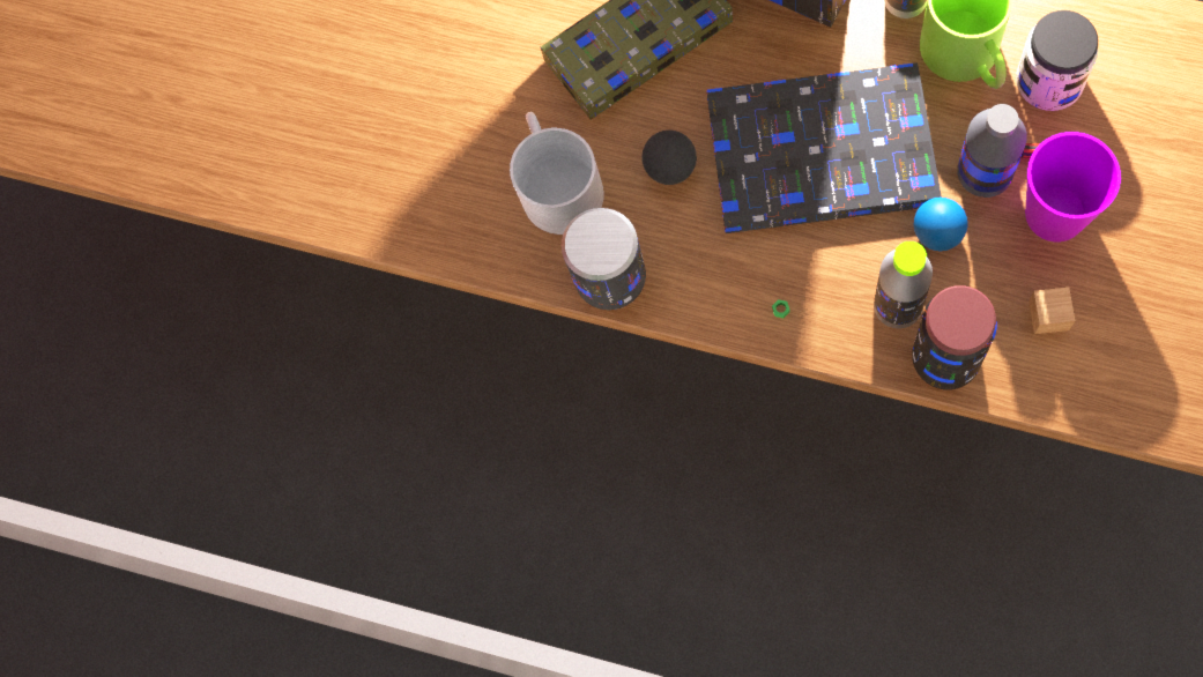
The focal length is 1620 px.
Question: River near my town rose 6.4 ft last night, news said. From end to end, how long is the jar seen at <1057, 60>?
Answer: 0.4 ft

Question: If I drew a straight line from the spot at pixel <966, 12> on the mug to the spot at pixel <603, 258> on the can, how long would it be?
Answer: 1.6 ft

